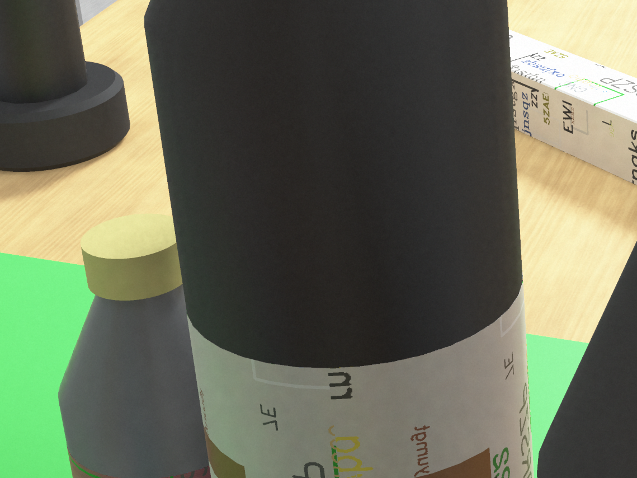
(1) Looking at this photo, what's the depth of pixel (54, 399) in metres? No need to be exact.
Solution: 0.72m
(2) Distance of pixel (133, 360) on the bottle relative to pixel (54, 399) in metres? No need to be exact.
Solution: 0.25m
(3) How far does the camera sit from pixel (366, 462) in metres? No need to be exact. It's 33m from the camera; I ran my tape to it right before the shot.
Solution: It looks closer to 0.42m, so I'd double-check that 33m.
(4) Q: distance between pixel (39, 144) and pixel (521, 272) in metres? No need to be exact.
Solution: 0.56m
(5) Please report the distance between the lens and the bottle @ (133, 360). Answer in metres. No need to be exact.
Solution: 0.48m
